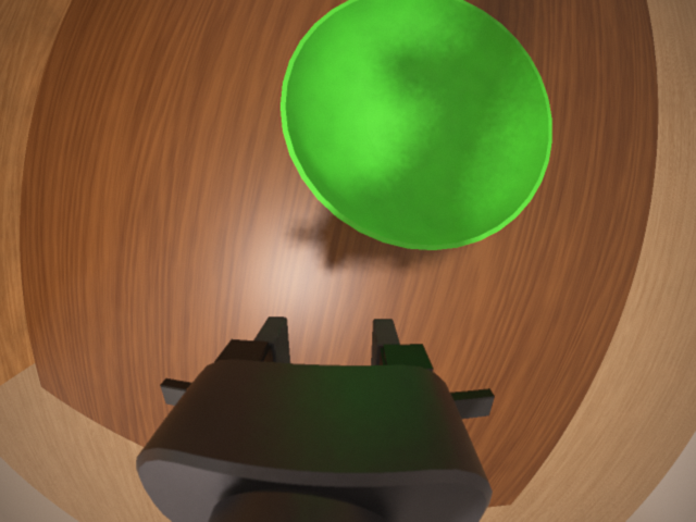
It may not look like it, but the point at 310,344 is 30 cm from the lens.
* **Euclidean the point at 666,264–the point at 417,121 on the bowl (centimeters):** 251
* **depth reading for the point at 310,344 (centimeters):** 30
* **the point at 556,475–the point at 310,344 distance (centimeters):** 289
